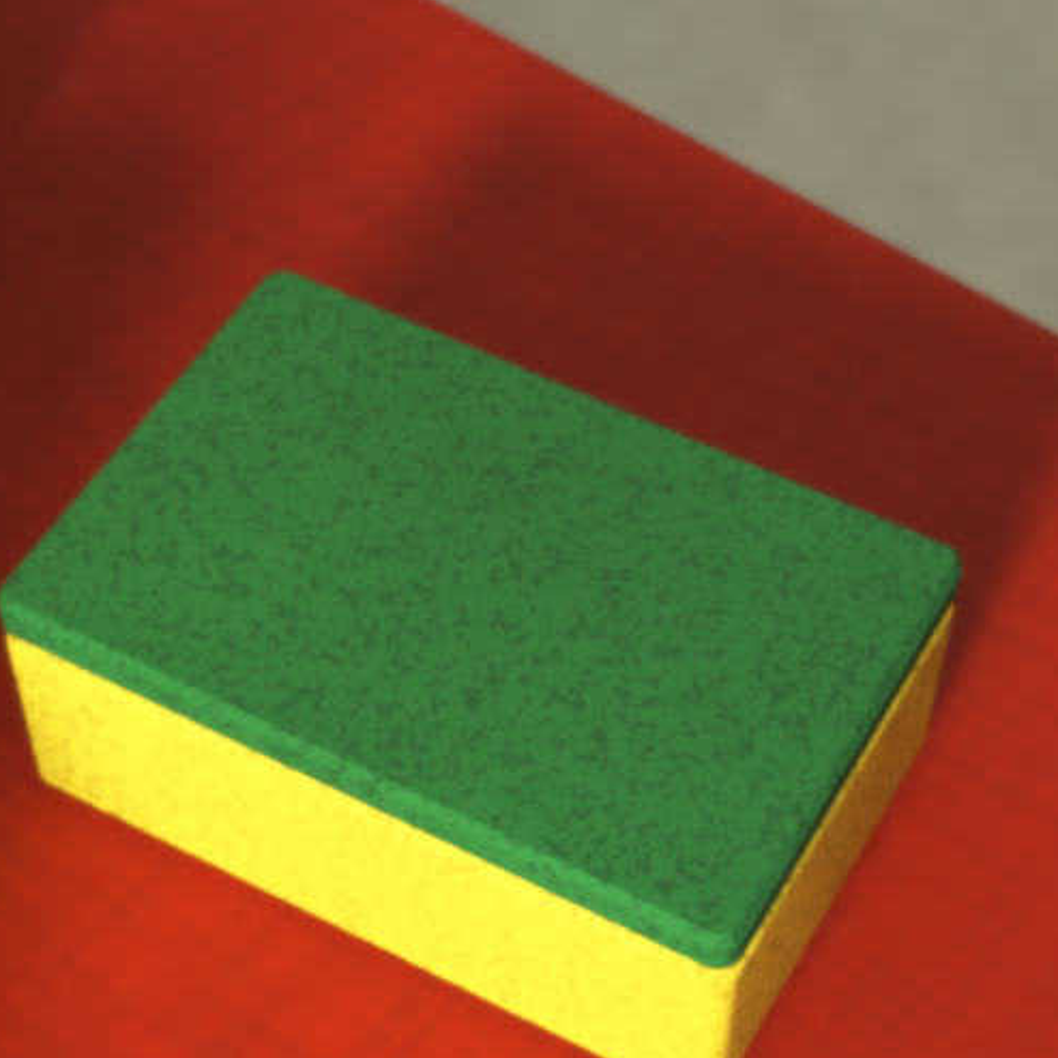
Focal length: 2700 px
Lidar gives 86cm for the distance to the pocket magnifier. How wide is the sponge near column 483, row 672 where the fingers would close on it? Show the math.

Distance from the camera ≈ 29.6 cm
Edge pixels: (334, 921), (593, 398)
Apparent size = √((593 - 334)² + (921 - 398)²) = 584 px
Actual size = distance from the camera · apparent size / focal length = 29.6 · 584 / 2700 = 6.4 cm
